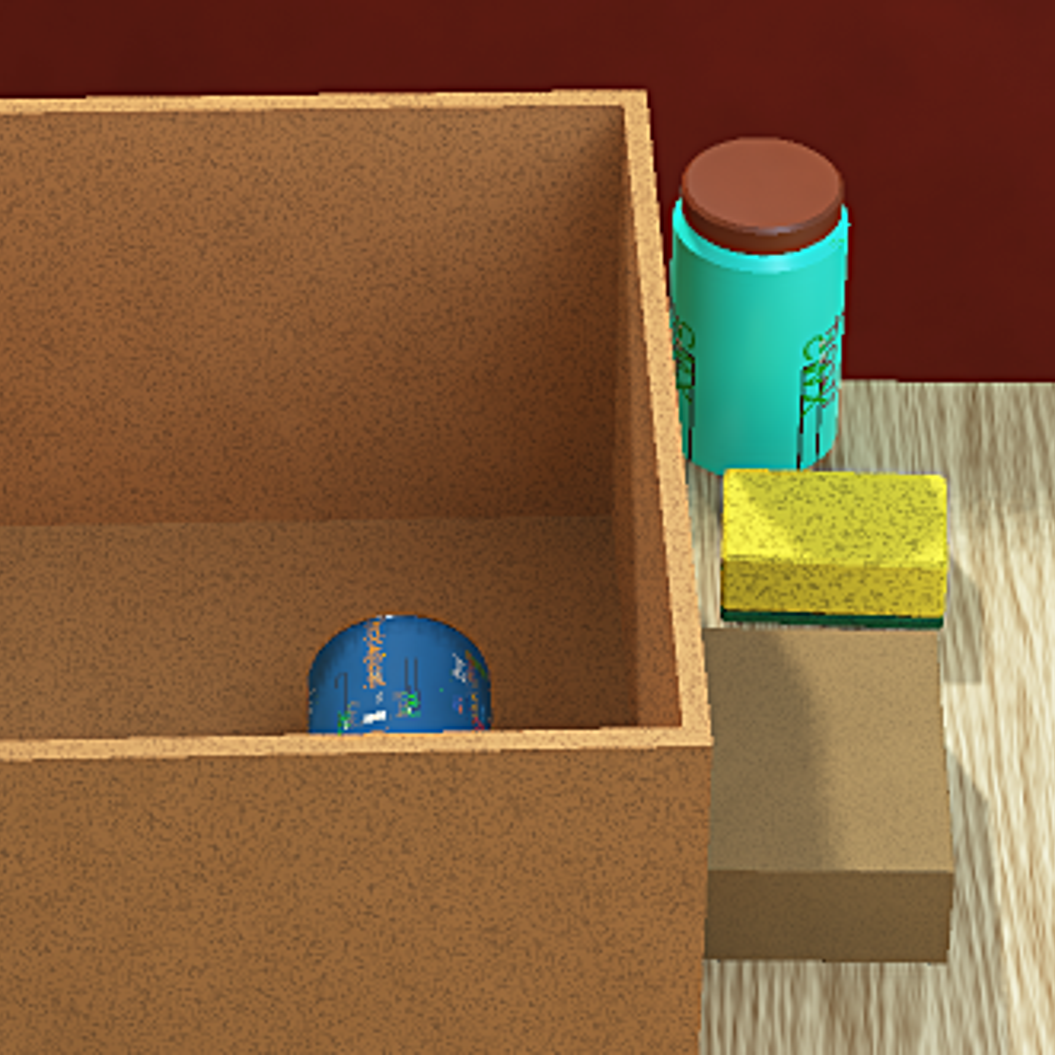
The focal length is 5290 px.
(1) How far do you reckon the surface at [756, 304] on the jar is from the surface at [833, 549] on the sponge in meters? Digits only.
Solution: 0.11
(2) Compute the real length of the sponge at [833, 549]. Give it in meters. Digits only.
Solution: 0.09
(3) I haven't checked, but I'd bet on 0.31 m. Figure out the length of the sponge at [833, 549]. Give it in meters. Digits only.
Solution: 0.09
